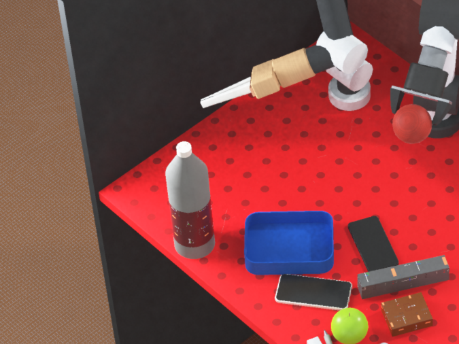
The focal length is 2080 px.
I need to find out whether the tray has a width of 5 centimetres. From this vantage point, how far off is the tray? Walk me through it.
Real size ≈ 19.2 cm
Edges: (244, 243), (333, 241)
Apparent size = √((333 − 244)² + (243 − 241)²) = 89 px
Distance from the camera = focal length × real size ÷ apparent size = 2080 × 19.2 ÷ 89 = 448.7 cm
